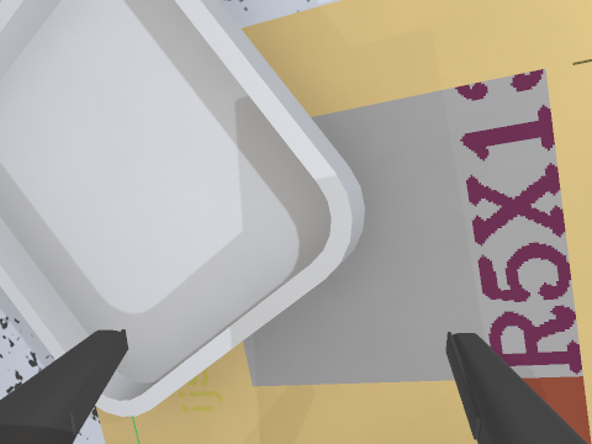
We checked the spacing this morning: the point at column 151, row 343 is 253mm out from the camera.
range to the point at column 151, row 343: 253mm
